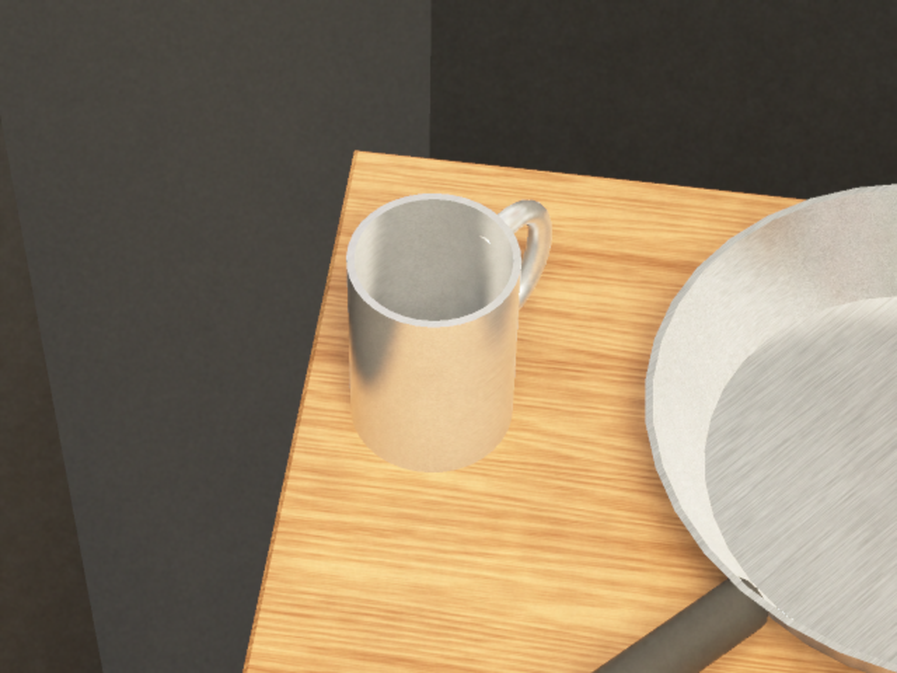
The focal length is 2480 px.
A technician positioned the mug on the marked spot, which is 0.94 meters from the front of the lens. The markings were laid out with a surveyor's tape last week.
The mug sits 0.94 meters from the camera.
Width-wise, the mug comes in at 0.06 meters.
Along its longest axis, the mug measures 0.11 meters.
